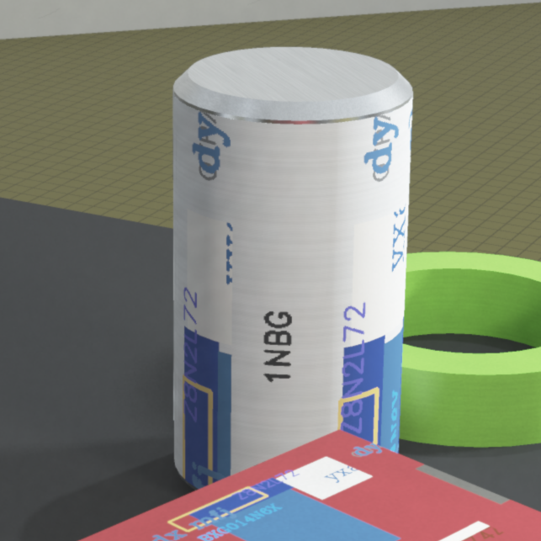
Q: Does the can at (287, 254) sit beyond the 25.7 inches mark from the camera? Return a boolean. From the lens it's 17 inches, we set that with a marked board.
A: False
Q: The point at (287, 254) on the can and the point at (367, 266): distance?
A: 0.7 inches
